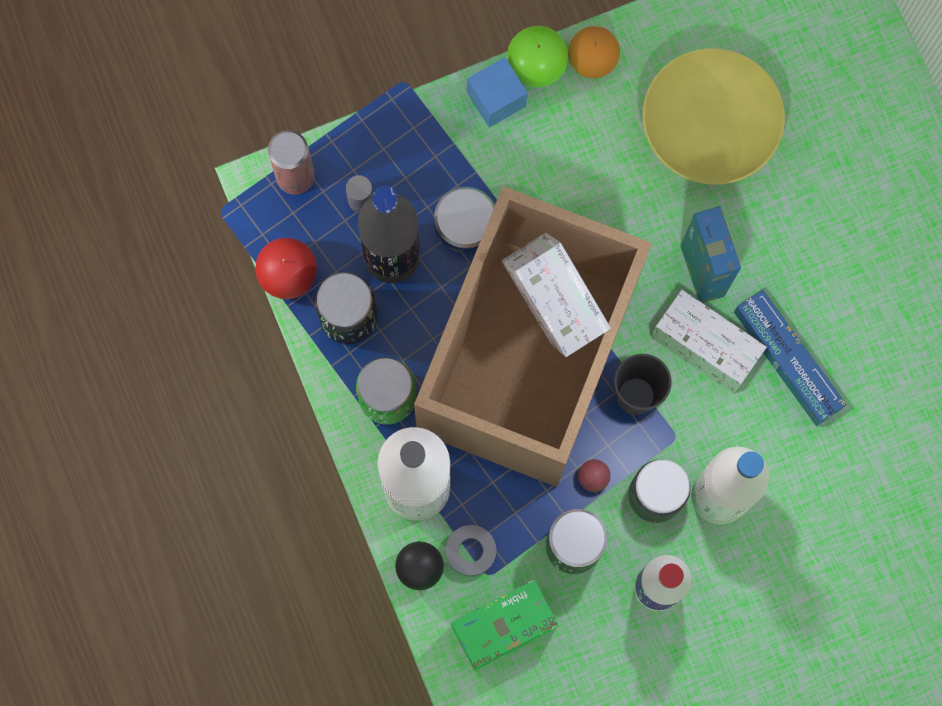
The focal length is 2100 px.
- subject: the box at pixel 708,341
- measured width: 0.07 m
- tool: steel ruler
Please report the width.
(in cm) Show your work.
True span = 7.0 cm, as given
There's nothing to calculate: the width is 7.0 cm.
